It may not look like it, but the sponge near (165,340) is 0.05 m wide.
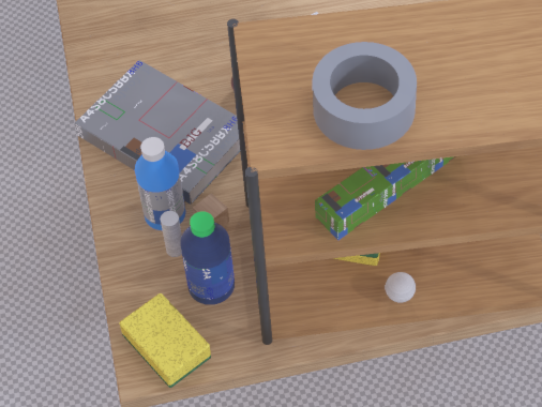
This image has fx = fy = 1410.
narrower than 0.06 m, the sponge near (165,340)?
Yes.
